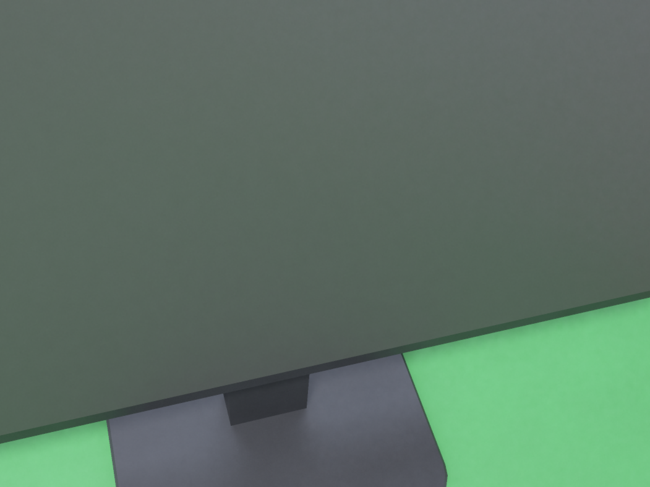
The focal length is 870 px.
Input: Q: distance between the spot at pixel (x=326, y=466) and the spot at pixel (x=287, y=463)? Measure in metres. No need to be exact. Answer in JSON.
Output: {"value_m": 0.03}
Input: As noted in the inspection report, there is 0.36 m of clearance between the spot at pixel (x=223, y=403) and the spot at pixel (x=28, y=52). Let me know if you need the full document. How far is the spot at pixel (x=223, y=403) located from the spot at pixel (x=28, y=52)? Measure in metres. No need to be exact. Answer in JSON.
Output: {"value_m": 0.36}
